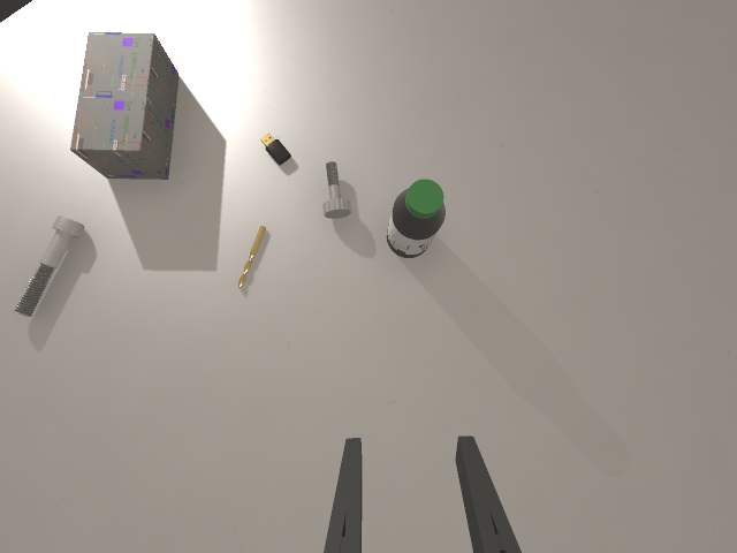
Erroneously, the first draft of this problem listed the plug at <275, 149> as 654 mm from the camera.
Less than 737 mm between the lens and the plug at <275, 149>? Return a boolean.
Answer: True
